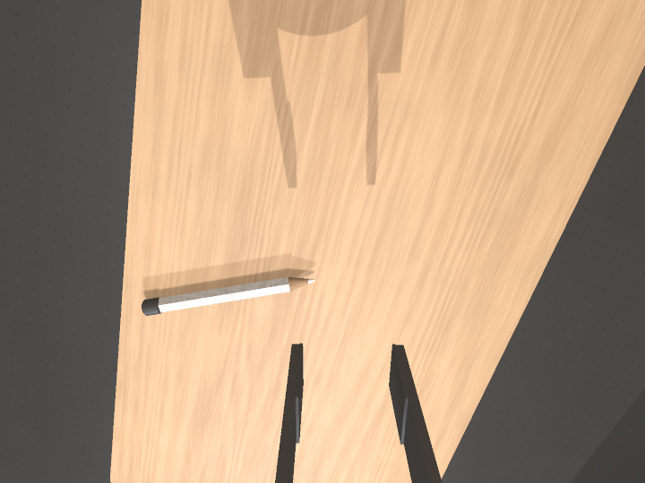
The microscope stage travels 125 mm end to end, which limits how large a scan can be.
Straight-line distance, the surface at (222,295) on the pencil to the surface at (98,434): 158 mm.
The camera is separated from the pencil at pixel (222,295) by 255 mm.
